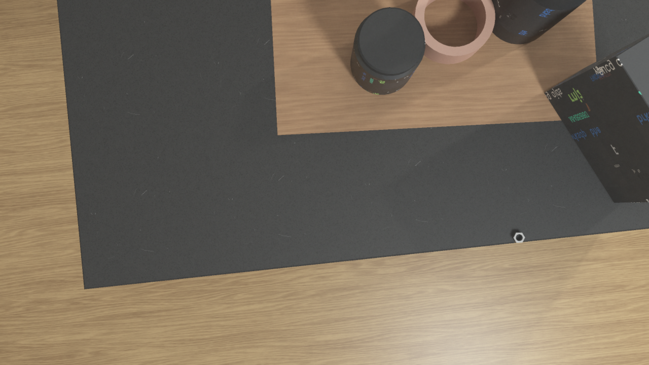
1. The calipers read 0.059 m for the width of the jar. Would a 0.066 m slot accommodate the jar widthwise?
Yes
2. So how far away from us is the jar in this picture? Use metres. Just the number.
0.574
